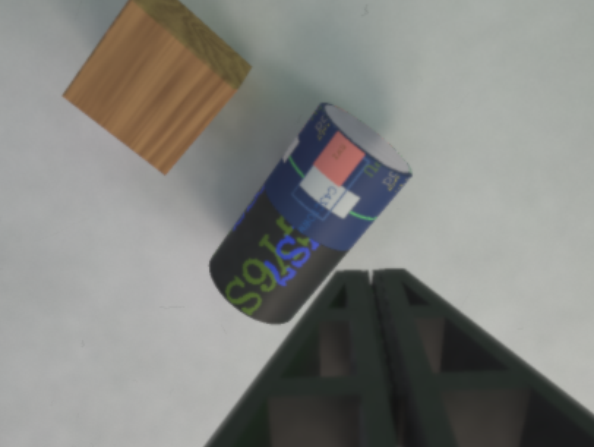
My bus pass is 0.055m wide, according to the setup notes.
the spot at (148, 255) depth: 0.186m
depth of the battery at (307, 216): 0.141m
